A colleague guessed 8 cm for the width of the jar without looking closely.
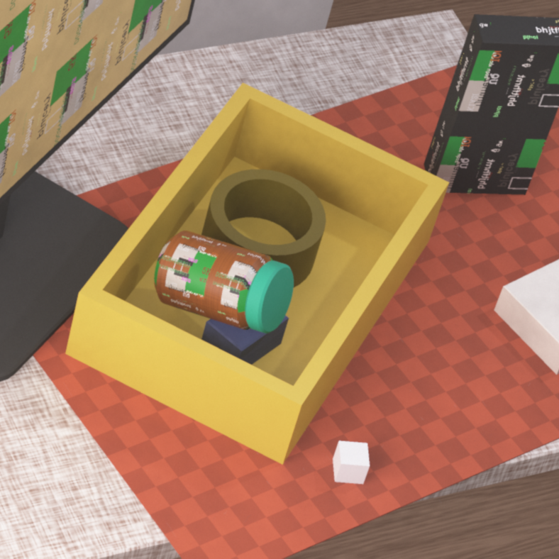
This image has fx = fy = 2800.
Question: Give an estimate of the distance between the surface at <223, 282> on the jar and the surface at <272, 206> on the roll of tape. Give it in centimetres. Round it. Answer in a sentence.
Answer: It's about 18 cm.

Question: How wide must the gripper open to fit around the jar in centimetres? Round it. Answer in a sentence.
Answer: That'd be about 6 cm.

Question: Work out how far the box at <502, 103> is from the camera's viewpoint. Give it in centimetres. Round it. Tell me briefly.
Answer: 241 cm.

